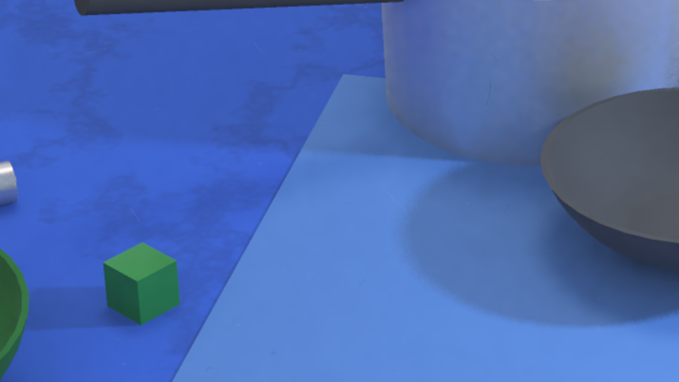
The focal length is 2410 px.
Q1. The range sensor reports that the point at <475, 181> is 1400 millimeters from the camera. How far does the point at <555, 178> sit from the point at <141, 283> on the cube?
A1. ~236 millimeters

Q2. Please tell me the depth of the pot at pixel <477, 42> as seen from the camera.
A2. ~1380 millimeters

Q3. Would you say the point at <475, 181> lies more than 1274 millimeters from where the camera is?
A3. yes

